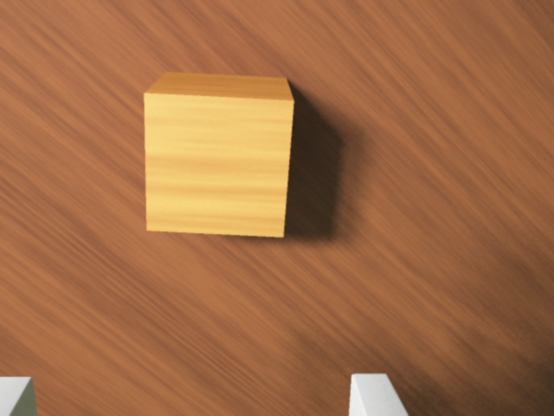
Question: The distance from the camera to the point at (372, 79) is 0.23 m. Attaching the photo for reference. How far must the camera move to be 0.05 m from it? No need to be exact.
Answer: 0.18 m

